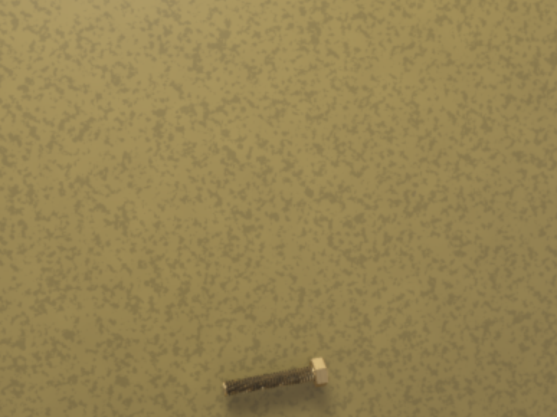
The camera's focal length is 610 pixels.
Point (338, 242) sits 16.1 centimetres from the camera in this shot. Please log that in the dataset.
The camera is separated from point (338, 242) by 16.1 centimetres.
